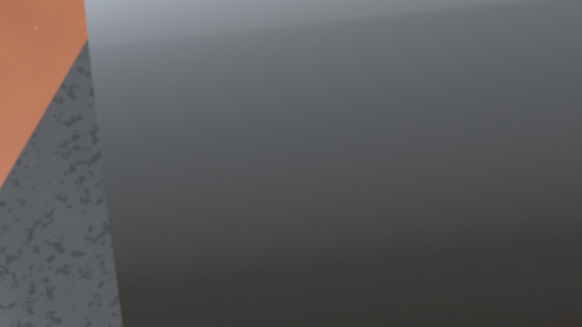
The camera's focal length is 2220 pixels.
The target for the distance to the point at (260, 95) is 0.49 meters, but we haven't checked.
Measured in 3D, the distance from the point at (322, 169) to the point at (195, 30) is 0.027 meters.
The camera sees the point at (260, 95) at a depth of 0.323 meters.
